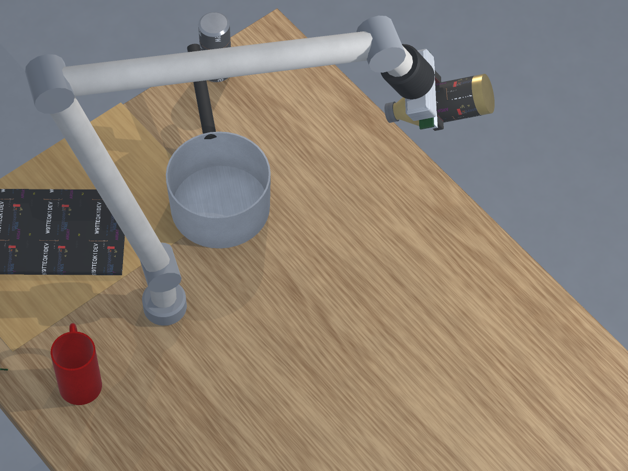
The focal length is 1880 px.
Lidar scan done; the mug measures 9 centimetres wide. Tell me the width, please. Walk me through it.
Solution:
True size ≈ 9.0 cm (from the question)
So the width is 9.0 cm.
